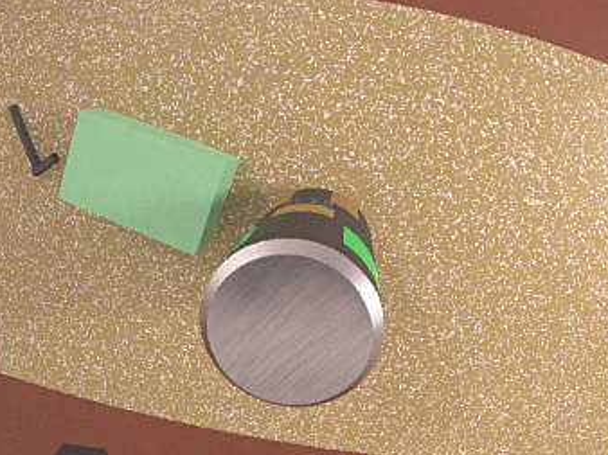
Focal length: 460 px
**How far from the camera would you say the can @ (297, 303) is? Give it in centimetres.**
15 cm

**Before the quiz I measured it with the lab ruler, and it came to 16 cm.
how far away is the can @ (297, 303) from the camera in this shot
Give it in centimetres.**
16 cm

